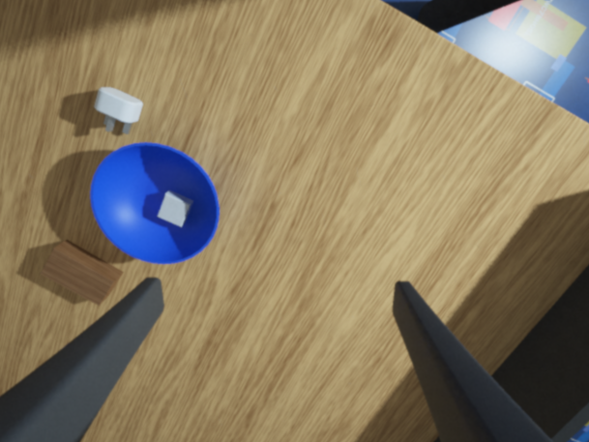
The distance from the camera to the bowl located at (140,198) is 45.3cm.
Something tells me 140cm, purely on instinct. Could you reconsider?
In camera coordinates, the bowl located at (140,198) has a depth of 45.3cm.
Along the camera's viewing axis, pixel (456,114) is 41cm out.
